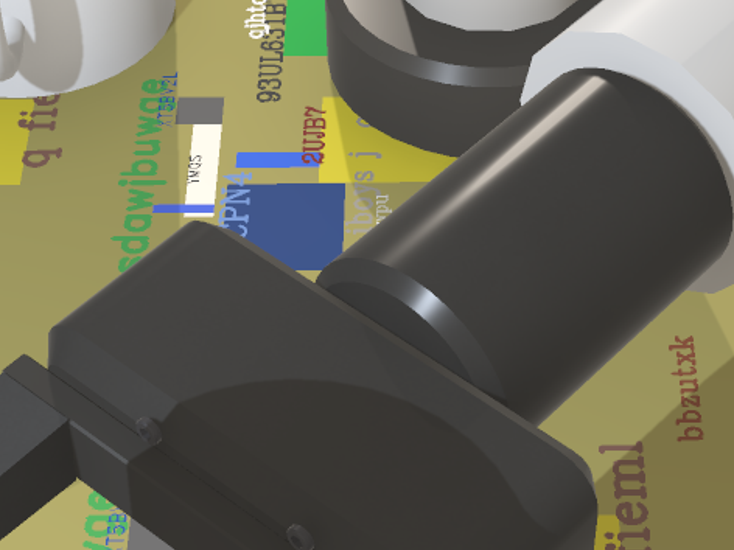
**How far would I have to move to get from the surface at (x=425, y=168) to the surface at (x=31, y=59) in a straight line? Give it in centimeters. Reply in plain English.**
Close to 12.5 cm.

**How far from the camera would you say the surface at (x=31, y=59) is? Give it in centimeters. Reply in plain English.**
76.3 cm from the camera.

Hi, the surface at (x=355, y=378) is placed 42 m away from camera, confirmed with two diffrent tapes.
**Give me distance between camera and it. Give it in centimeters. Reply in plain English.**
Roughly 42 cm. The 42 m figure must have the wrong number or unit.

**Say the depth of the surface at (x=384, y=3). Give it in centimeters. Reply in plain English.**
Somewhere near 74.5 cm.

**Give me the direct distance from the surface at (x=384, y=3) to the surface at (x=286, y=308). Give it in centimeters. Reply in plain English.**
~32.7 cm

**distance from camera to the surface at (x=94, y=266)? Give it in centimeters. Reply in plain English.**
Looks like 71.7 cm.

